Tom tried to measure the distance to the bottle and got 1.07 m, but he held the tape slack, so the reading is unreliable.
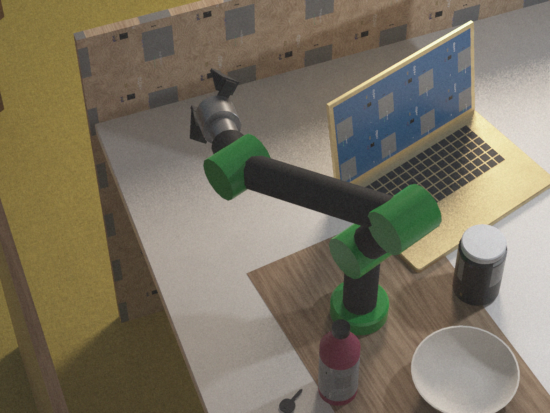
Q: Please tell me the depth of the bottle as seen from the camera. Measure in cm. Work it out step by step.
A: True size ≈ 6.5 cm
Edges: (319, 361), (359, 363)
Apparent size = √((359 − 319)² + (363 − 361)²) = 40 px
Focal length ≈ 1420 px
Depth = focal length × true size ÷ apparent size = 1420 × 6.5 ÷ 40 = 230.8 cm
